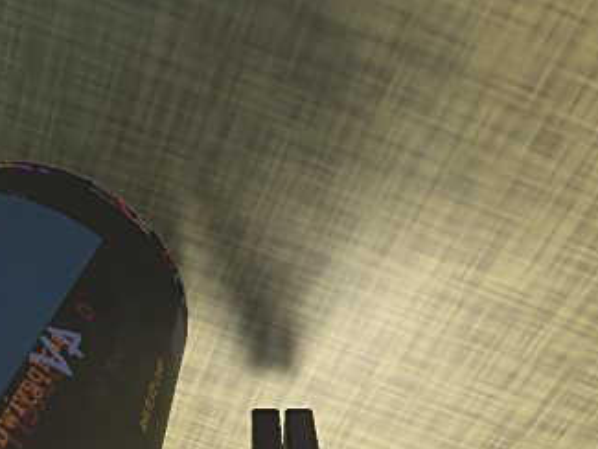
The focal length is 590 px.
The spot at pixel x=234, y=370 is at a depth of 14.7 centimetres.
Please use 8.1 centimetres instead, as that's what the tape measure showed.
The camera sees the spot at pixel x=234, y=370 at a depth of 8.1 centimetres.
